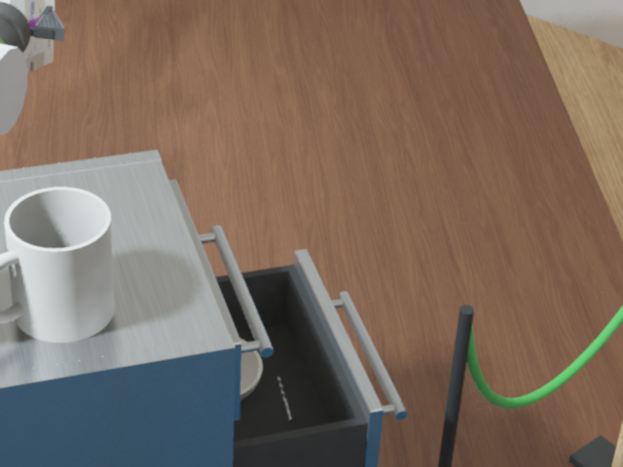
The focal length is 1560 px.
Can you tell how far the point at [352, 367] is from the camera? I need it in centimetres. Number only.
135.8
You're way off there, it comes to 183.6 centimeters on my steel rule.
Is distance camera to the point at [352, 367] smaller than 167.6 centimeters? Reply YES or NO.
NO
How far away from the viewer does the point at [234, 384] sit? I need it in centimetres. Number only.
164.4
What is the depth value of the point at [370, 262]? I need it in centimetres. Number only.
288
